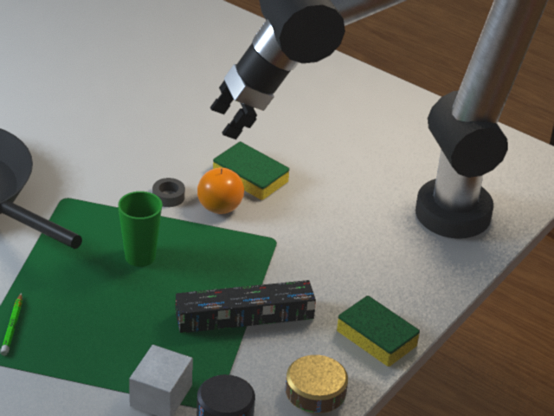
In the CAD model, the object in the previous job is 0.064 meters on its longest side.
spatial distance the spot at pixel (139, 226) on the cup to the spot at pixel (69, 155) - 0.32 meters.
